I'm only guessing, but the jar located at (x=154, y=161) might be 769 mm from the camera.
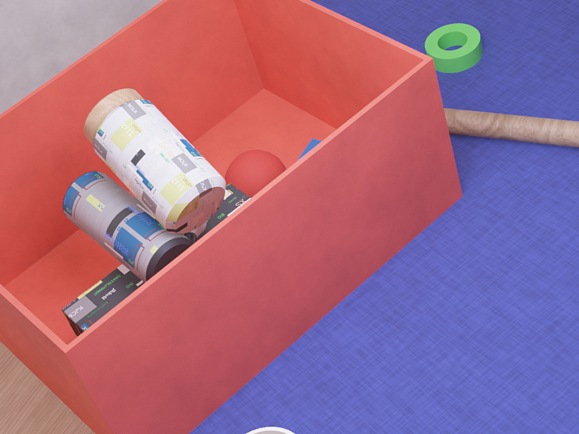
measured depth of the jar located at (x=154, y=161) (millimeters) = 1052
